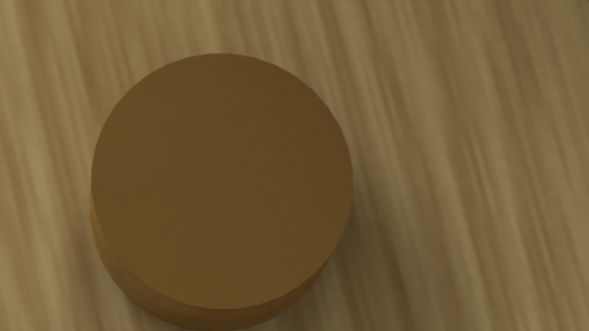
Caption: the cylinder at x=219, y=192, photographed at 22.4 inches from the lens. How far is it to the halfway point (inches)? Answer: 11.2 inches
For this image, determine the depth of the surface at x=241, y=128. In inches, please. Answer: 22.6 inches
